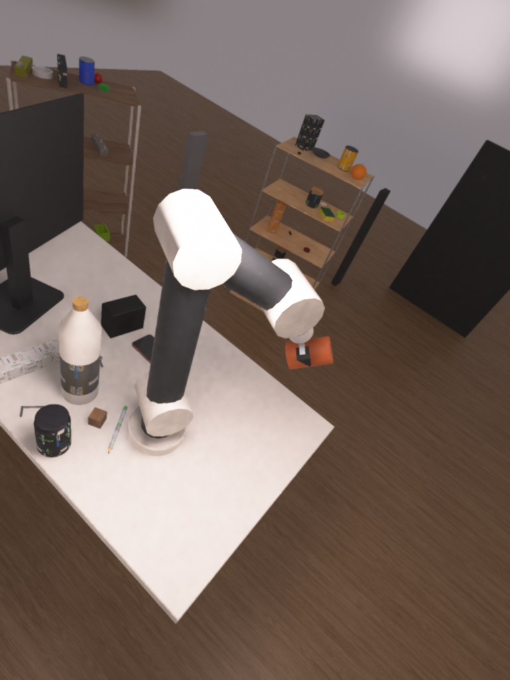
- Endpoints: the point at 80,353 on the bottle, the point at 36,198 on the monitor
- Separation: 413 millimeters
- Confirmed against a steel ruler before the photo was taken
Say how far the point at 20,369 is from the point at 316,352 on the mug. 640 millimeters
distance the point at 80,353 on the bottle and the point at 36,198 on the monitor 413 millimeters
